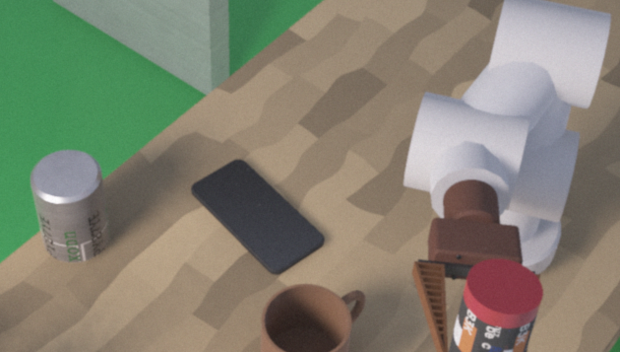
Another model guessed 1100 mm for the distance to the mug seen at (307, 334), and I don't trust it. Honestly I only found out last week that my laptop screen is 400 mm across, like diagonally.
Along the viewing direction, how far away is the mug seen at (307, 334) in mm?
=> 1198 mm.
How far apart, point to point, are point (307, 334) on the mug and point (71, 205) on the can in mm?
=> 279 mm.
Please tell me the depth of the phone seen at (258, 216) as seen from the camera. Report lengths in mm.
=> 1293 mm.
